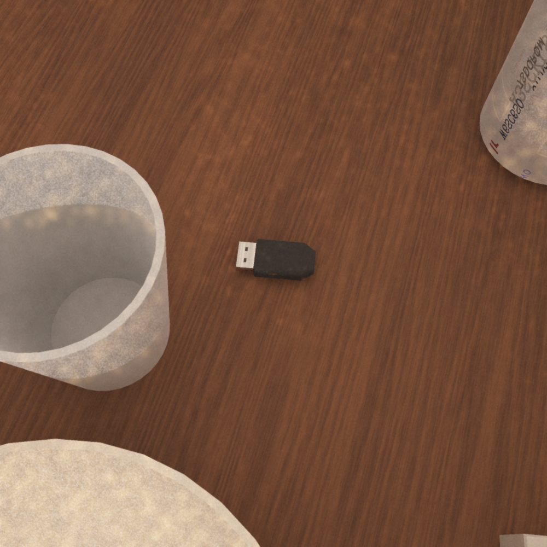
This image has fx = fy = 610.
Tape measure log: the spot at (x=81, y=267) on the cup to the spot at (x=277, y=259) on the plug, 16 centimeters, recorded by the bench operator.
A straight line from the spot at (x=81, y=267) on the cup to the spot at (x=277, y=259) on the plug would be 16 centimeters long.
